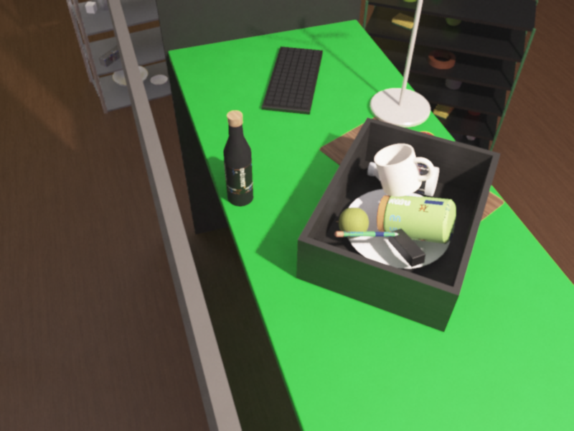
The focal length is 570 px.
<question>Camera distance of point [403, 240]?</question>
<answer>Looks like 110.9 cm.</answer>
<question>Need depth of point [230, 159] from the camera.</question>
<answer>Roughly 117.1 cm from the viewpoint.</answer>
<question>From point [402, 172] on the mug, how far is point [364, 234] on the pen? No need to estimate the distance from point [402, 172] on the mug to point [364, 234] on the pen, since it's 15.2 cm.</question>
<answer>I get 15.2 cm.</answer>
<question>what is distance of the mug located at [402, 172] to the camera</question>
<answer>The depth is 112.6 cm.</answer>
